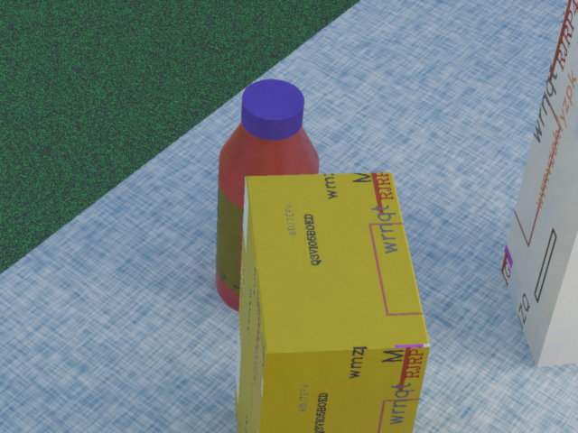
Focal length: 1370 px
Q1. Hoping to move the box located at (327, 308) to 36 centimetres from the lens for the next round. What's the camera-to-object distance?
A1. The camera sees the box located at (327, 308) at a depth of 53 centimetres.

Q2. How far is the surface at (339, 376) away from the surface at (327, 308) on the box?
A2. The segment joining the surface at (327, 308) on the box and the surface at (339, 376) has a length of 2.7 centimetres.

